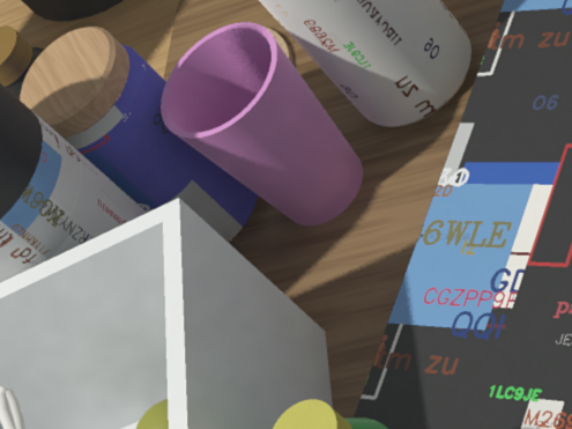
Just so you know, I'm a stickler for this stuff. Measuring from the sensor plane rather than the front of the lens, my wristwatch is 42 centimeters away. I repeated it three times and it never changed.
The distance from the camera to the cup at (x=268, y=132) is 81 centimeters.
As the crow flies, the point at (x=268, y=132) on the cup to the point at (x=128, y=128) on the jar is 6.8 centimeters.
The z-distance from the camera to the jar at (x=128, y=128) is 82.8 centimeters.
